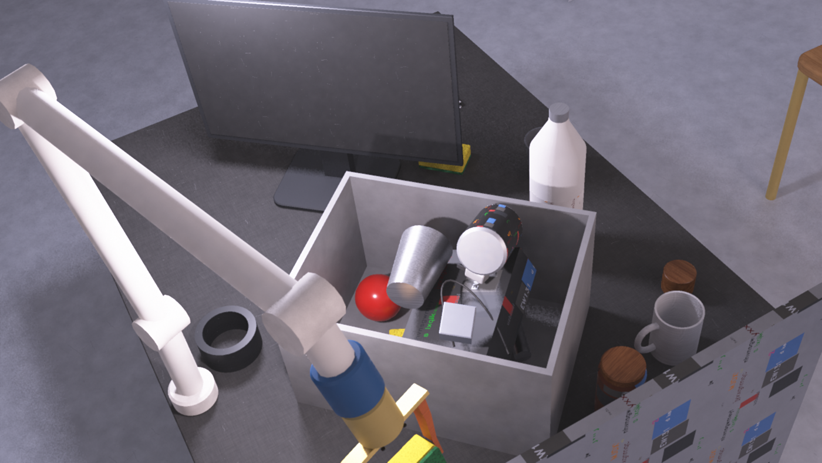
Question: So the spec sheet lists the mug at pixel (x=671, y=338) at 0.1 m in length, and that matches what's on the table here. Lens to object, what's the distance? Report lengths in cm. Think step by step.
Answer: Actual span = 10.0 cm (given)
Endpoints: (658, 361), (689, 293)
Span in the image = √((689 − 658)² + (361 − 293)²) = 75 px
Focal length ≈ 910 px
Depth = focal length × actual span ÷ span in the image = 910 × 10.0 ÷ 75 = 121.3 cm
